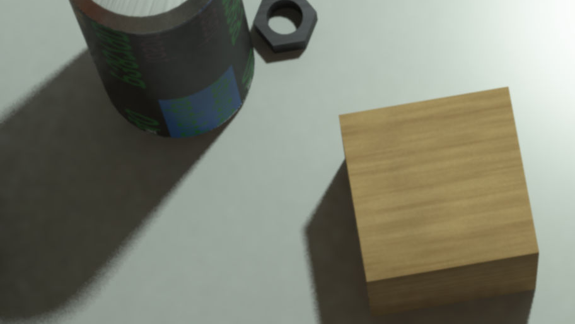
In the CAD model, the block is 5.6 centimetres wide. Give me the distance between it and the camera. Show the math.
Physical size = 5.6 cm, as given
Edge pixels: (355, 216), (527, 186)
Size in the image = √((527 − 355)² + (216 − 186)²) = 175 px
Focal length ≈ 3190 px
Distance from the camera = focal length × physical size ÷ size in the image = 3190 × 5.6 ÷ 175 = 102.1 cm
